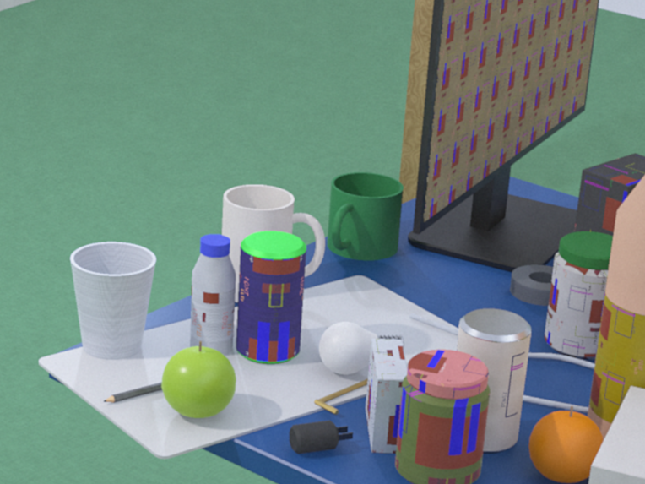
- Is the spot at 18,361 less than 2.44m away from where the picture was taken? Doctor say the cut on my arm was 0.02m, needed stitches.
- nope
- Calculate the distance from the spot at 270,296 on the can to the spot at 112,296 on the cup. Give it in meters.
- 0.16m
